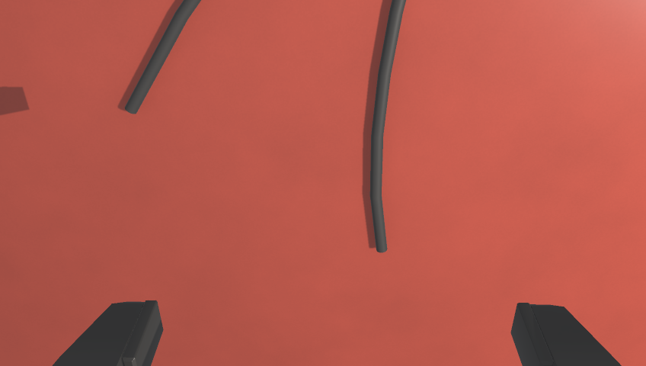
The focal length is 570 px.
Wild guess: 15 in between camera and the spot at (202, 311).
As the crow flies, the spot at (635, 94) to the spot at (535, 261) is 3.8 in.
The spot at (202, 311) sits 12.6 in from the camera.
